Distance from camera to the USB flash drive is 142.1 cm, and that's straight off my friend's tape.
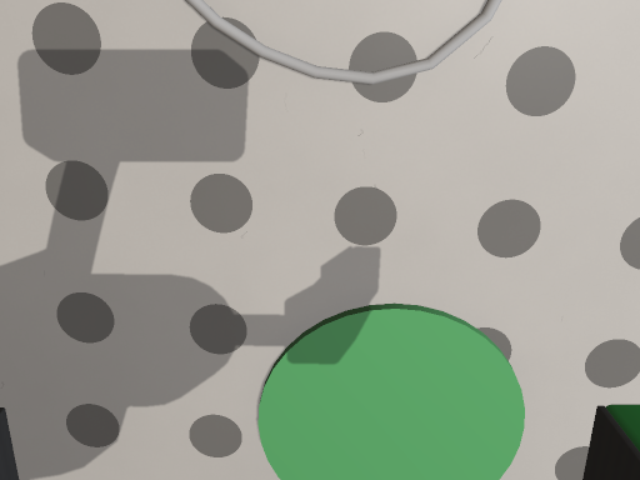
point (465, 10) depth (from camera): 17.9 cm
